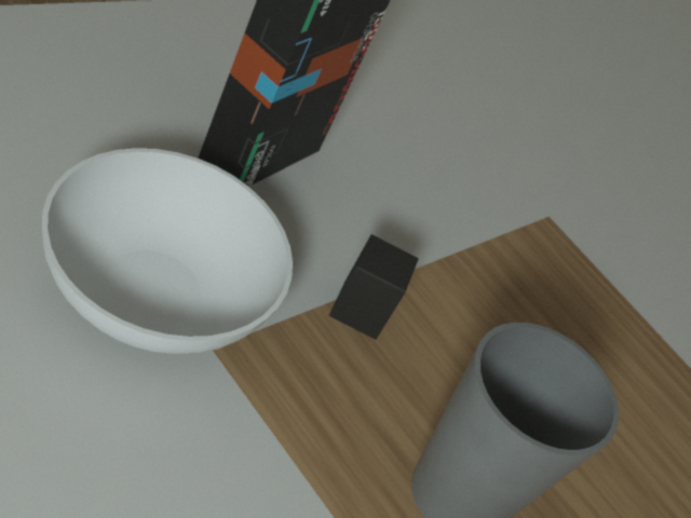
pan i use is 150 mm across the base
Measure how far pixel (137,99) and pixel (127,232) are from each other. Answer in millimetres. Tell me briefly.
Taking depth into account, pixel (137,99) and pixel (127,232) are 131 mm apart.
